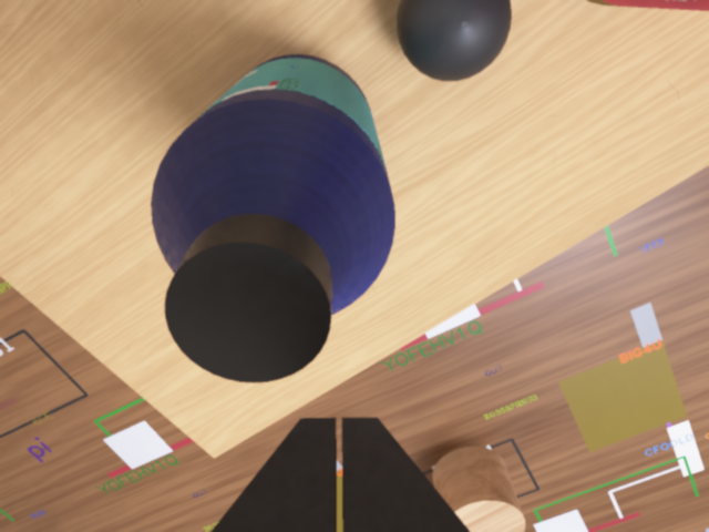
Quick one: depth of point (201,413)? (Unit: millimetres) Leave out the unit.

293

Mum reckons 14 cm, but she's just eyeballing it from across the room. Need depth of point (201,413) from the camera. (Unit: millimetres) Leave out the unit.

293

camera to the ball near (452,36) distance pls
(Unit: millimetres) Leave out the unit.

174

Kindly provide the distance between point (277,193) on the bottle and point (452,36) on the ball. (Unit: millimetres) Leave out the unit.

100

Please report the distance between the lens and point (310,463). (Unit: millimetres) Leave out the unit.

84

